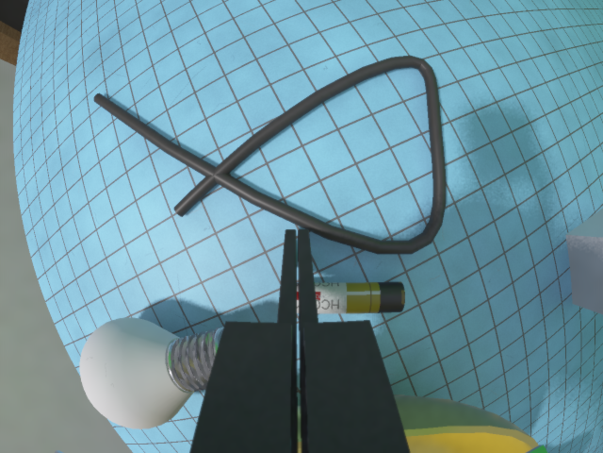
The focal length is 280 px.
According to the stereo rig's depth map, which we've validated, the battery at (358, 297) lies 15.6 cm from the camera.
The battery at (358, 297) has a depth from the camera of 15.6 cm.
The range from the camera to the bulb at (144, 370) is 12.2 cm.
